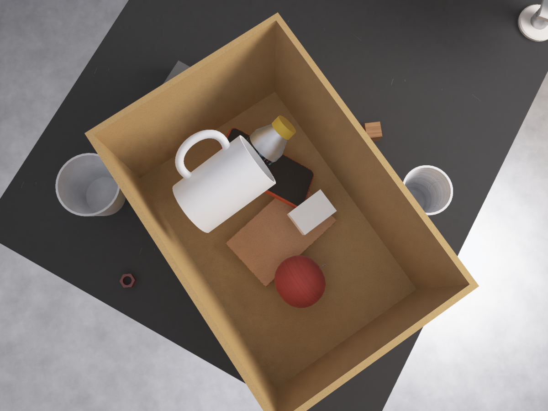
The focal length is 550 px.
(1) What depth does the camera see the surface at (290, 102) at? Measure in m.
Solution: approximately 0.798 meters
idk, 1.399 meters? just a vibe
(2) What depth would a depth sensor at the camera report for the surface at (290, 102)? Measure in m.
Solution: approximately 0.798 meters
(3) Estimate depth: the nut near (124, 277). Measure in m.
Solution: approximately 0.789 meters
